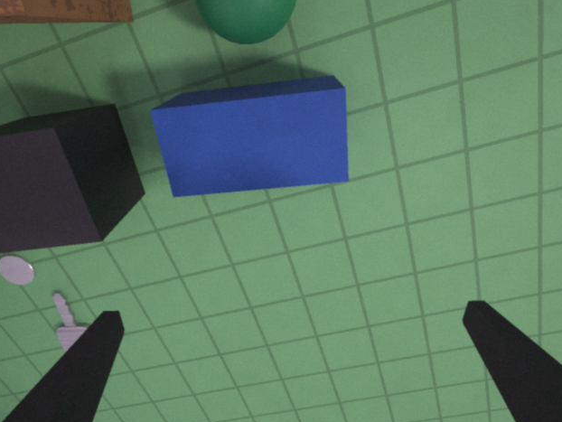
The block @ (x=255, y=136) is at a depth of 134 mm.
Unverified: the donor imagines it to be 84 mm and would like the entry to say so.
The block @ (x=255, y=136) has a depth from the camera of 134 mm.
